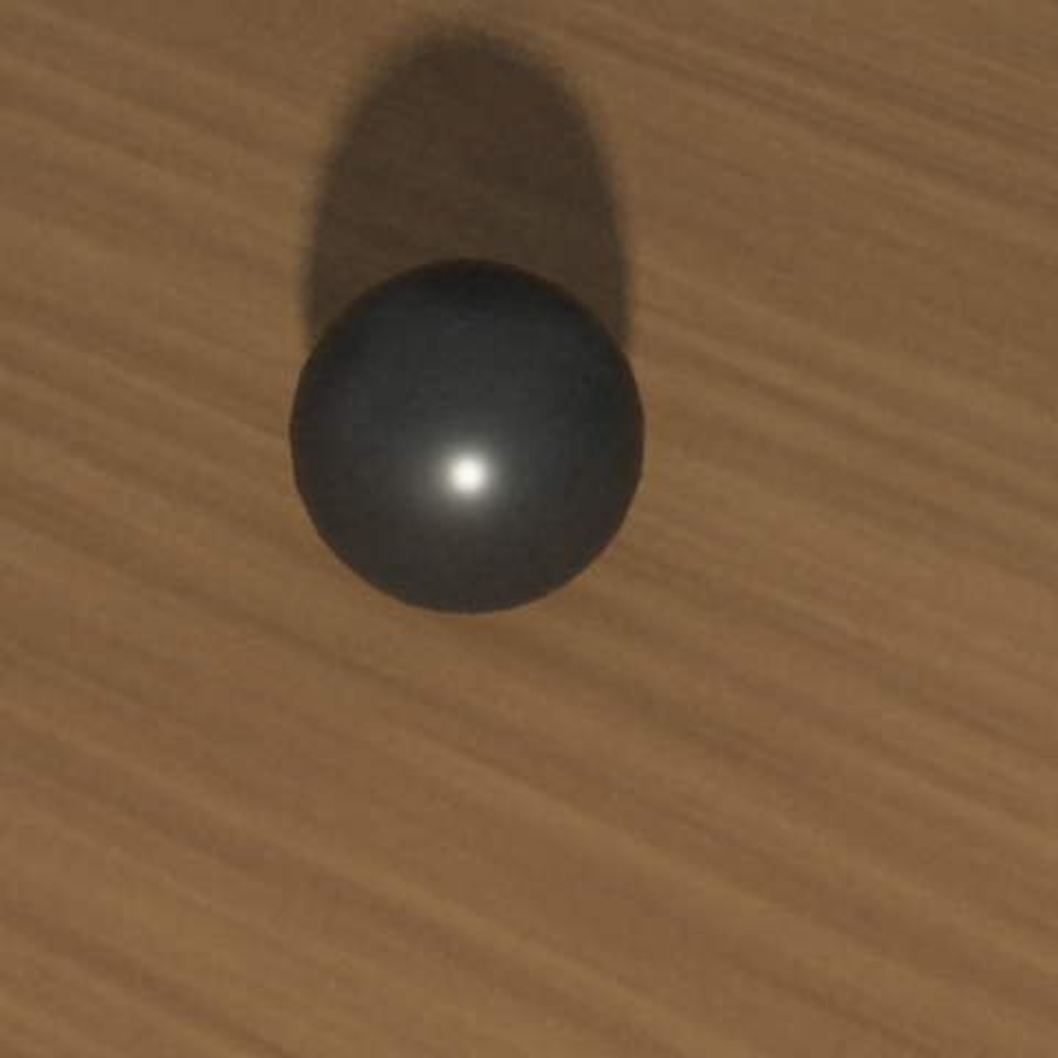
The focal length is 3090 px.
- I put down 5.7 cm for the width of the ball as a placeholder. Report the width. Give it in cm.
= 5.5
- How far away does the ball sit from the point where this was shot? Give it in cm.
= 46.6
